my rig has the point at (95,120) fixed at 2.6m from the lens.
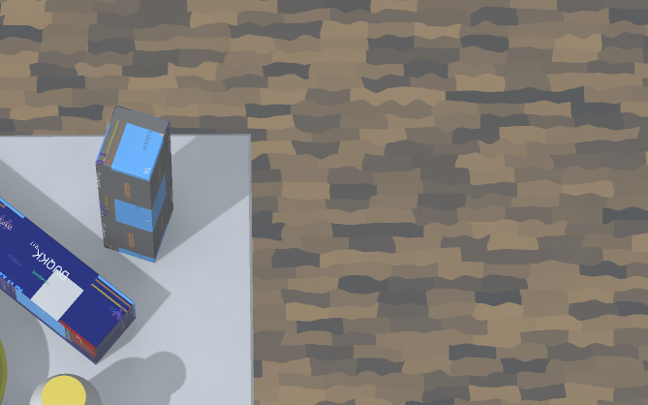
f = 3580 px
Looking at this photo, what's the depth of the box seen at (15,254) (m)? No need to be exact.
1.8
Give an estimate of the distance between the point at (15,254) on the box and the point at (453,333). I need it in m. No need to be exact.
0.8
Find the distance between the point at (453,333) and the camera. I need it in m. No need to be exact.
2.6
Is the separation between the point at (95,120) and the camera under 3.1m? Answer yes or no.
yes
